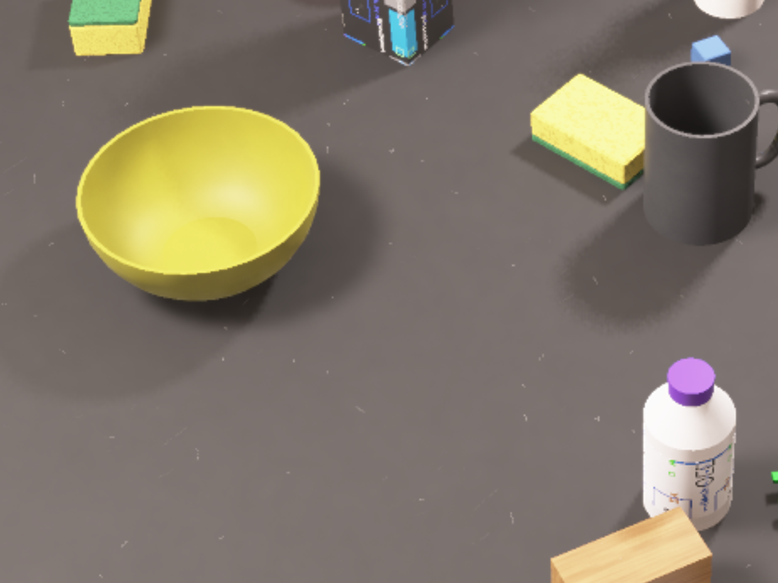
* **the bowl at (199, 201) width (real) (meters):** 0.17
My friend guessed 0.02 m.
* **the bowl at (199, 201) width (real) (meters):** 0.17
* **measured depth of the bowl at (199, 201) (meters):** 1.71
